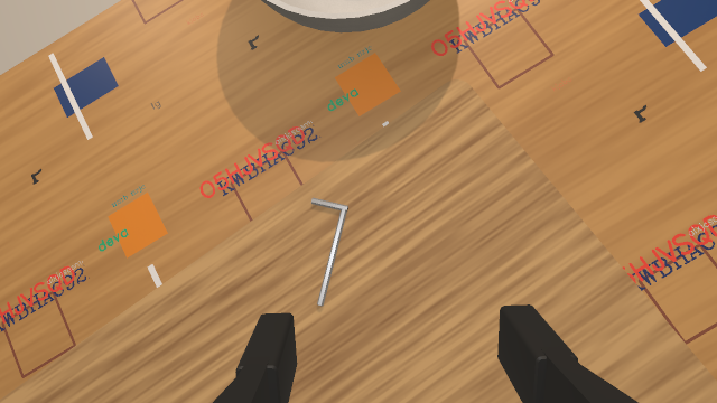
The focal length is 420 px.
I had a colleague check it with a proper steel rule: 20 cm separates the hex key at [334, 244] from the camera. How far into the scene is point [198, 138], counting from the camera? 22 cm
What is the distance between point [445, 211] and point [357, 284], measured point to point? 5.5 cm
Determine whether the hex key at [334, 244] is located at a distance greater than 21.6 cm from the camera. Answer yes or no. no
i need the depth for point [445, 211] 19.9 cm
